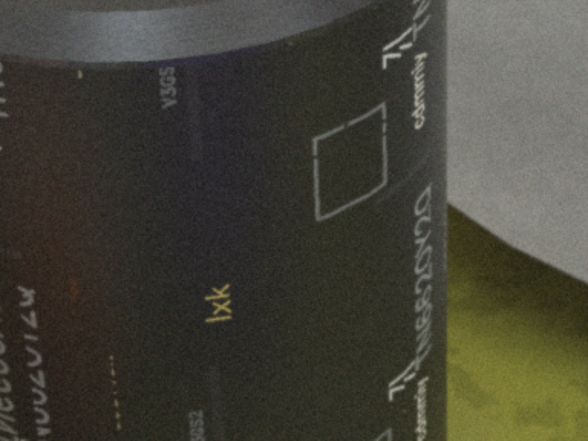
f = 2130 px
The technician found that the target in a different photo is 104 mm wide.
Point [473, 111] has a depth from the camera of 397 mm.
